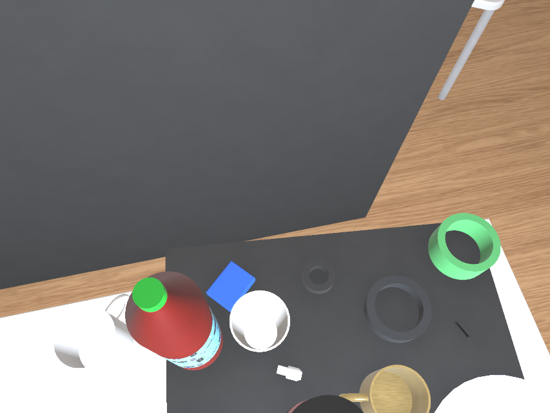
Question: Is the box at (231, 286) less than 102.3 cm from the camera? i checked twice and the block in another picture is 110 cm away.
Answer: yes

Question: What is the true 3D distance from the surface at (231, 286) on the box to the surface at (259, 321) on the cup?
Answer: Roughly 7.1 cm.

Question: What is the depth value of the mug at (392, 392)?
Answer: About 68.3 cm.

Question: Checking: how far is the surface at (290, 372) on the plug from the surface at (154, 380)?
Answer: That's roughly 20.7 cm.

